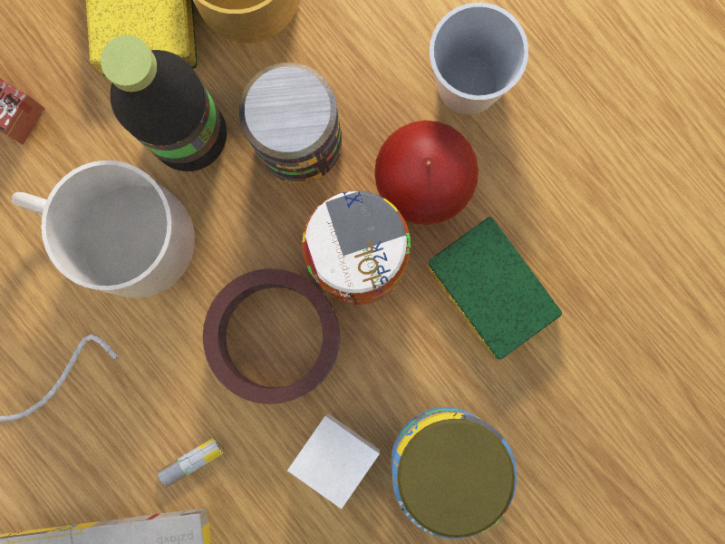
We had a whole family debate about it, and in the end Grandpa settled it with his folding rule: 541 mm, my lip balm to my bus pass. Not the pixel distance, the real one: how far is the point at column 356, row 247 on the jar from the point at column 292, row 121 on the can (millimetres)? 95
